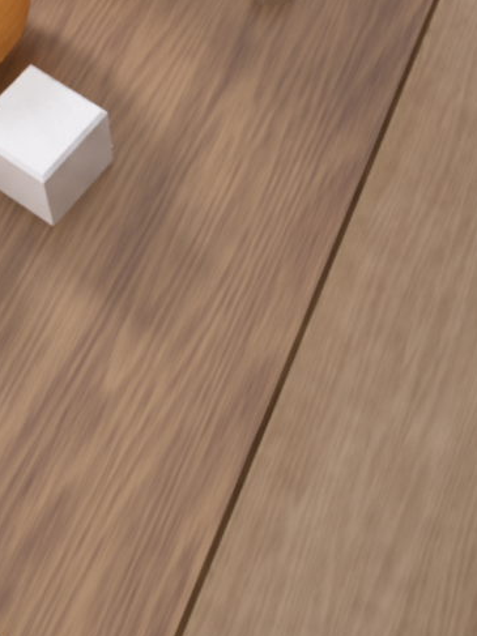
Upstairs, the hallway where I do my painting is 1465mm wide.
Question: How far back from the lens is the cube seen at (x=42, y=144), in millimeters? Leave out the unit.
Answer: 301

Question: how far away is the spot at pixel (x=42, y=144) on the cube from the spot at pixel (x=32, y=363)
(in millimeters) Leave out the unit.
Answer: 65

